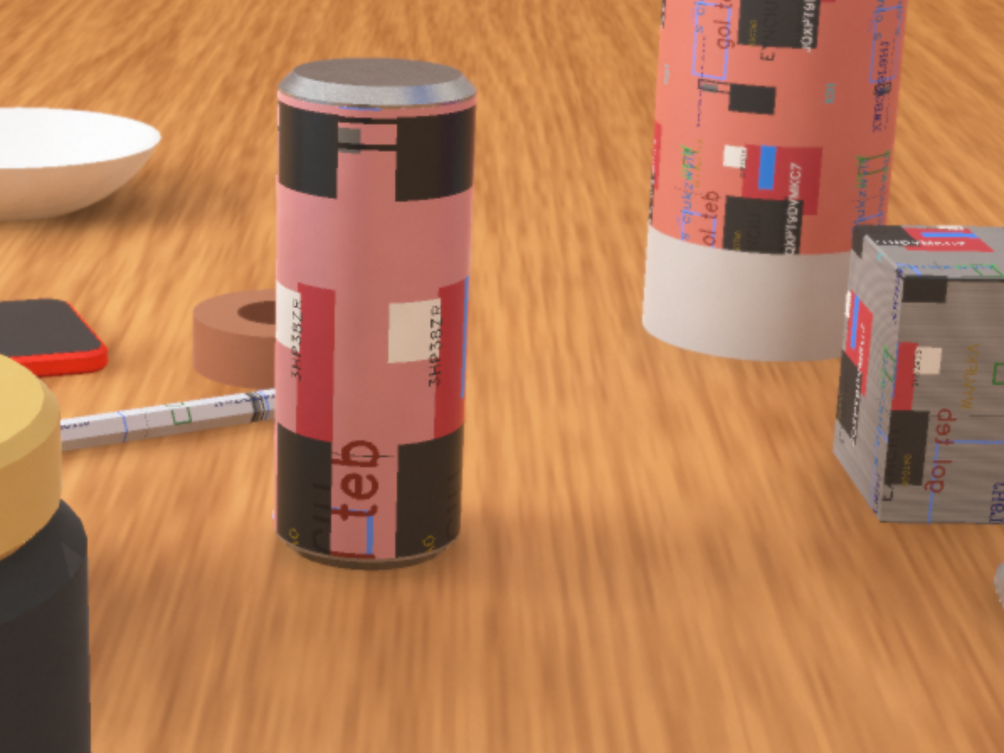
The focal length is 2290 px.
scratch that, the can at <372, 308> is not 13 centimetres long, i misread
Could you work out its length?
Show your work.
Distance ≈ 62.1 cm
Endpoints: (371, 569), (377, 58)
Size in the image = √((377 - 371)² + (569 - 58)²) = 511 px
Actual size = distance · size in the image / focal length = 62.1 · 511 / 2290 = 13.9 cm
